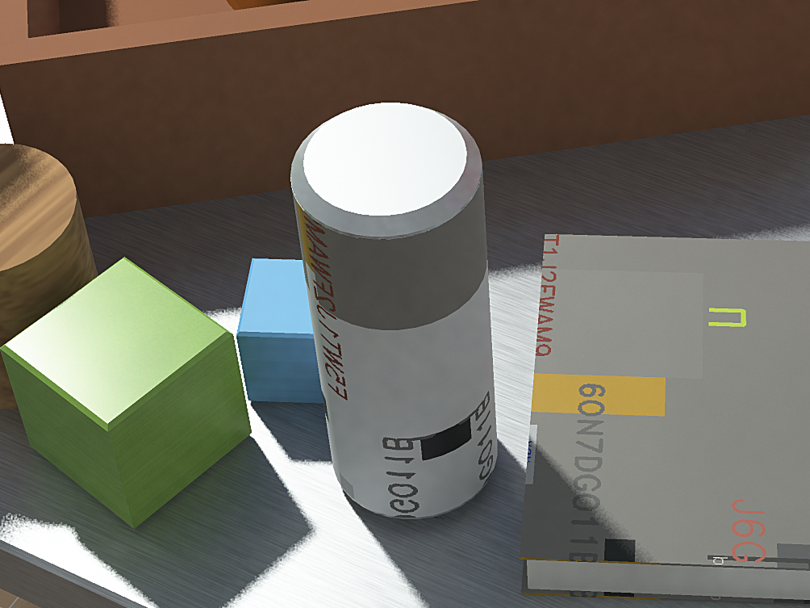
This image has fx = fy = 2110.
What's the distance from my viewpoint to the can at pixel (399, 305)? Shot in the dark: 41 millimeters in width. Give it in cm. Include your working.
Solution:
Real span ~ 5.1 cm
Edges: (312, 323), (489, 298)
Apparent span = sqrt((489 - 312)**2 + (323 - 298)**2) = 179 px
Distance from the camera = focal length * real span / apparent span = 2110 * 5.1 / 179 = 60.1 cm
